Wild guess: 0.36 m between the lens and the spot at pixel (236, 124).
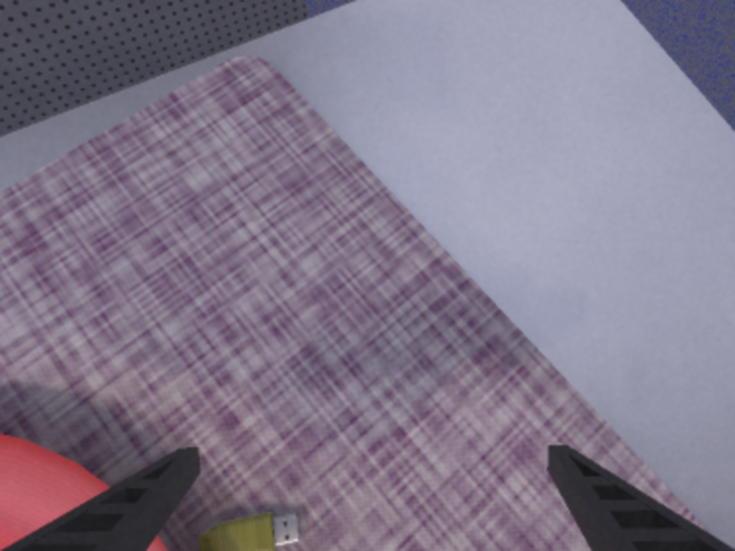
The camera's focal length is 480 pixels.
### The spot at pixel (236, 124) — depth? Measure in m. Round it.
That's 0.19 m.

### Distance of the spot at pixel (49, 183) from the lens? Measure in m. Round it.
It's roughly 0.18 m from the lens.

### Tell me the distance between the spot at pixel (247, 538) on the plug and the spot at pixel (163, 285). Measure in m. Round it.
0.08 m or so.

